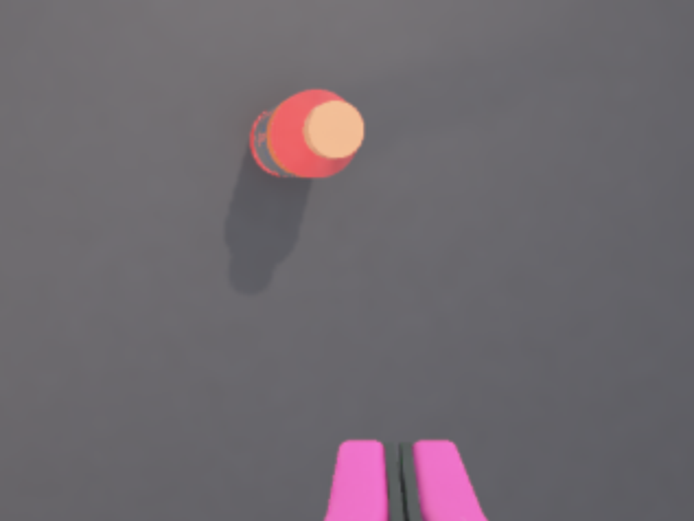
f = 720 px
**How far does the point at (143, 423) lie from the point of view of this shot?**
508 mm

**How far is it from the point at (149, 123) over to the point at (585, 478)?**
452 mm

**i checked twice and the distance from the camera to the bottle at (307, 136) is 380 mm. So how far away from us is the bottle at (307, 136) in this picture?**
380 mm

